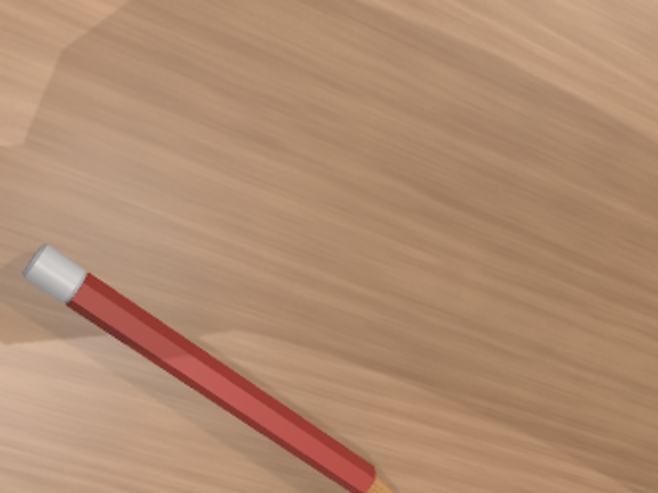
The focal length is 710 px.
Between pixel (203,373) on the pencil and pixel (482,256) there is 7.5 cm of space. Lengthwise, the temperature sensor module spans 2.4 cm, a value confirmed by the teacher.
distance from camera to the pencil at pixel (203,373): 15 cm
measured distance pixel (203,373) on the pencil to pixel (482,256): 7.5 cm
